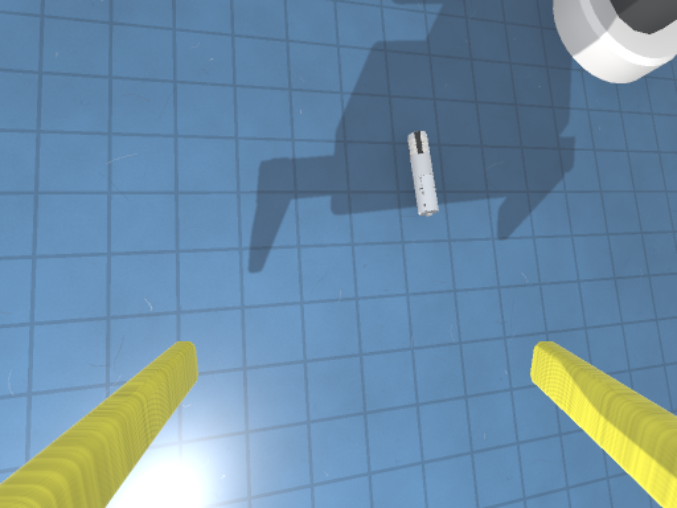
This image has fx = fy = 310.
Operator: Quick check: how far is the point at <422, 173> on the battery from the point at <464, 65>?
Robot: Around 84 mm.
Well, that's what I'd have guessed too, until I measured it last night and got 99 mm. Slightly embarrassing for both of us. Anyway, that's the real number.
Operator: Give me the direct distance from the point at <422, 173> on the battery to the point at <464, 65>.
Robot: I get 99 mm.
